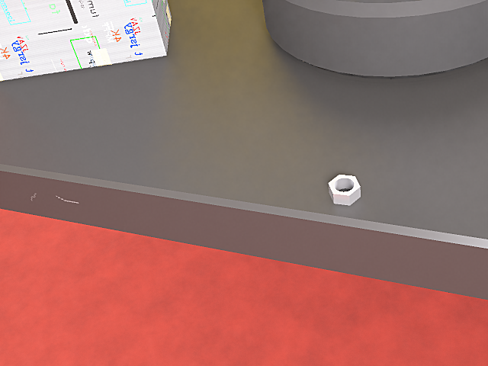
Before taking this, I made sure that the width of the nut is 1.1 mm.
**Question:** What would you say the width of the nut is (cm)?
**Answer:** I think there's been a mix-up: it looks like 1.1 centimetres, not 1.1 mm.

